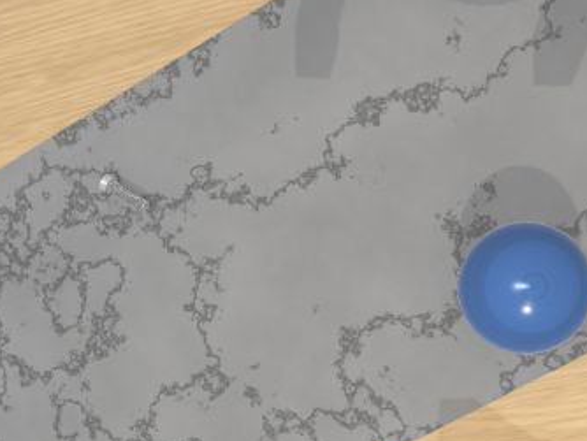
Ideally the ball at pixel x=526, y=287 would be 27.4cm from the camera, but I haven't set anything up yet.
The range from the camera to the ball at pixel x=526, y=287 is 23.3cm.
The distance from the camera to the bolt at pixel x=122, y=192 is 33cm.
